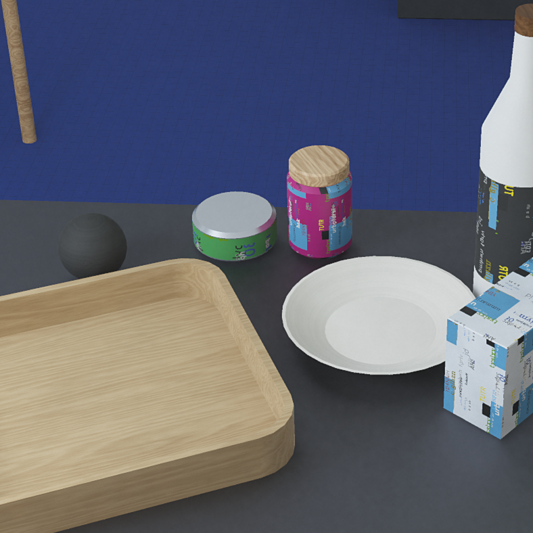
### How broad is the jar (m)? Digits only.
0.06

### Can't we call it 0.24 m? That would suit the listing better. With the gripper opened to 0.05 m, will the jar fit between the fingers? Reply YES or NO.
NO

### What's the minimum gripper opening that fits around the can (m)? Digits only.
0.08

